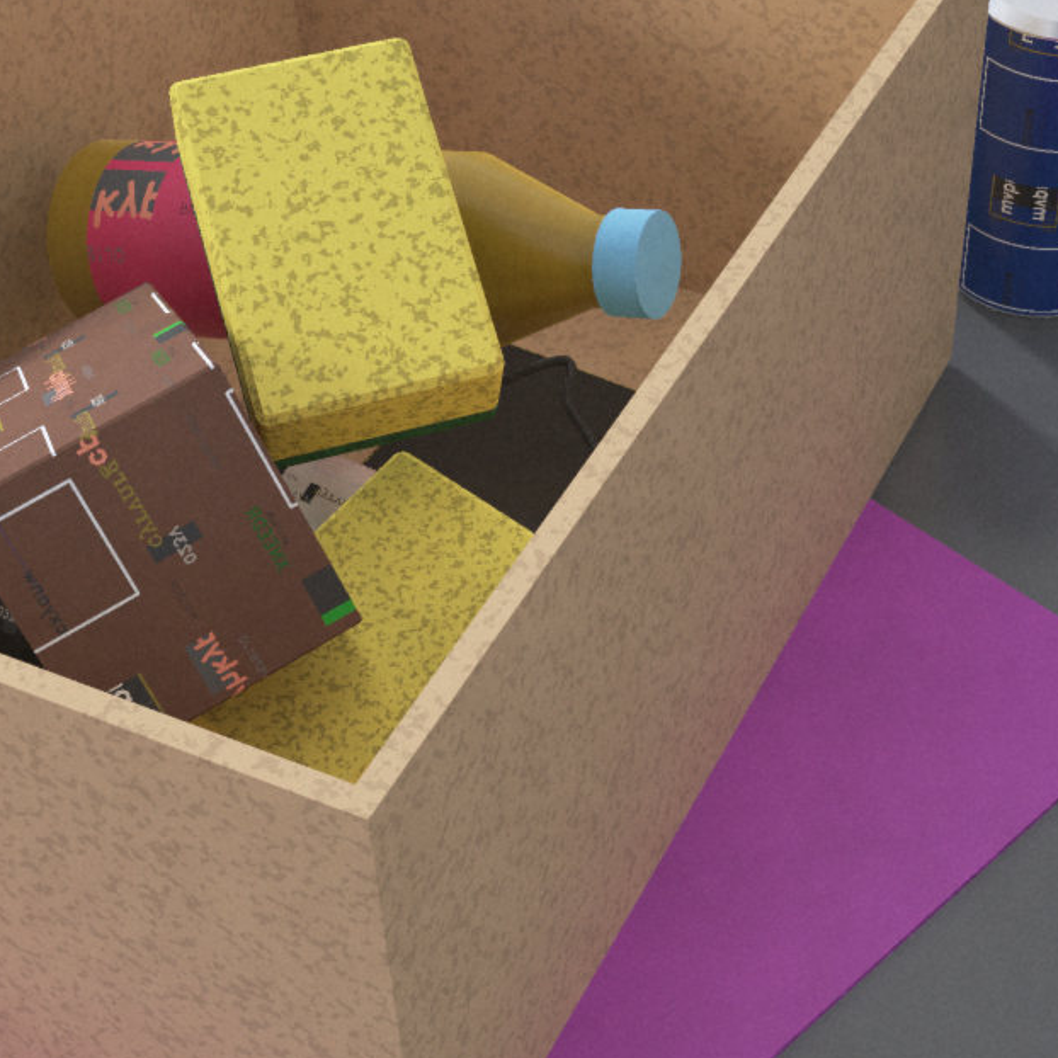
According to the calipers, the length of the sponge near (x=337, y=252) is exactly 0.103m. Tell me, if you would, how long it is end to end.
0.103m
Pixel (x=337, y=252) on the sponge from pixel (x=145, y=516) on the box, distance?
About 0.098m
